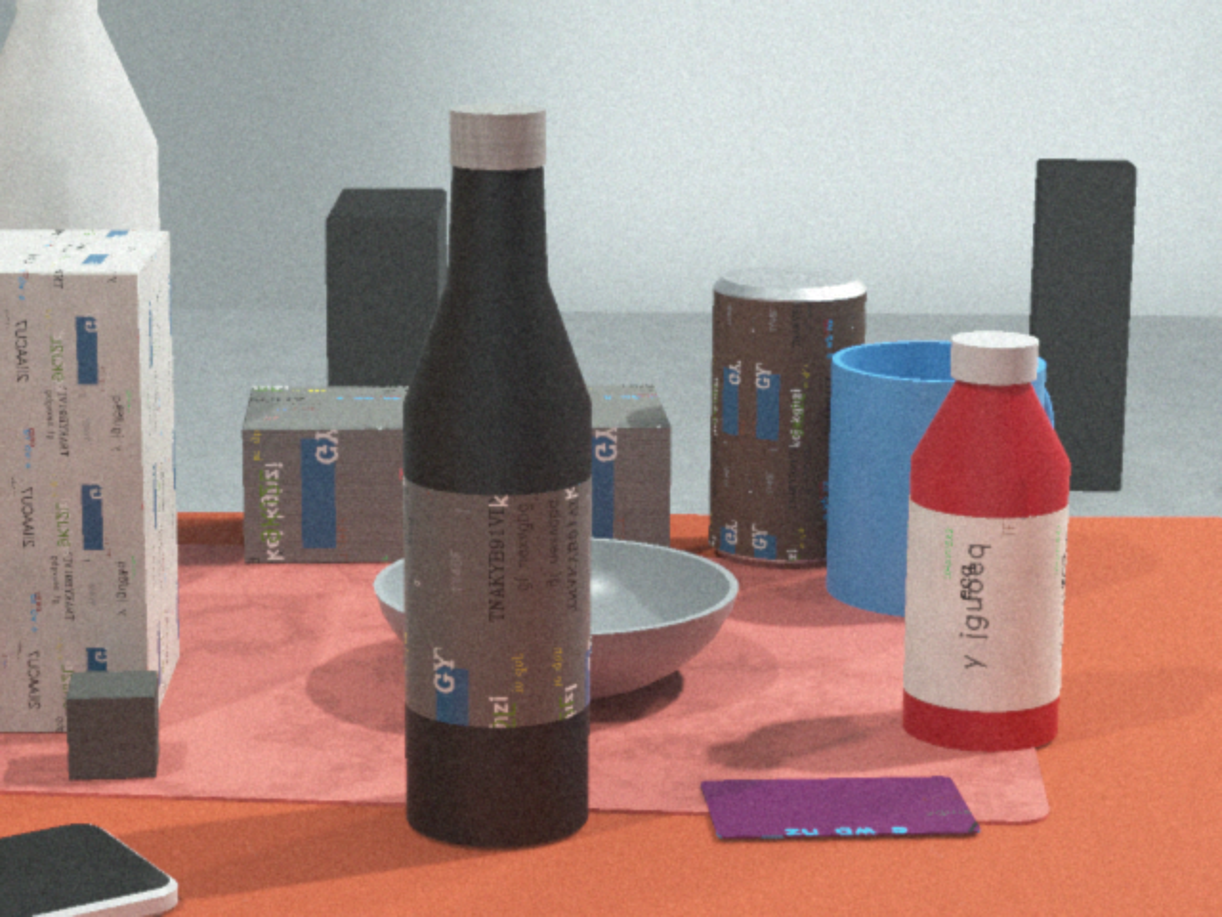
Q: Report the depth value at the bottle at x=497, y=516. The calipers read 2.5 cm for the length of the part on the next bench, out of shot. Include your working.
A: Real span ≈ 23.4 cm
Edge pixels: (497, 104), (497, 847)
Apparent span = 847 - 104 = 743 px
Focal length ≈ 2930 px
Distance from the camera = focal length * real span / apparent span = 2930 * 23.4 / 743 = 92.3 cm
